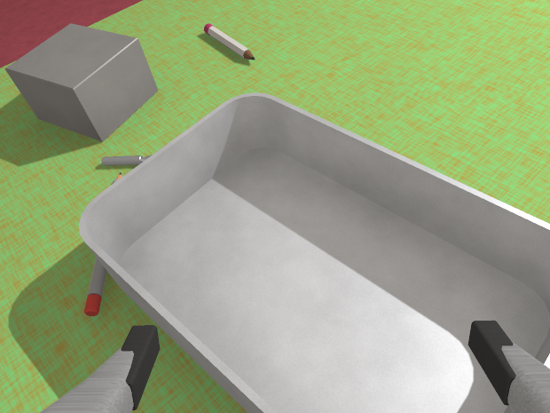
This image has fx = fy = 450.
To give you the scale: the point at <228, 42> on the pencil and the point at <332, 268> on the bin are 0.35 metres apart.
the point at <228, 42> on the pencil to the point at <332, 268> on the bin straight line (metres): 0.35
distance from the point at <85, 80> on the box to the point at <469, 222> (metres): 0.37
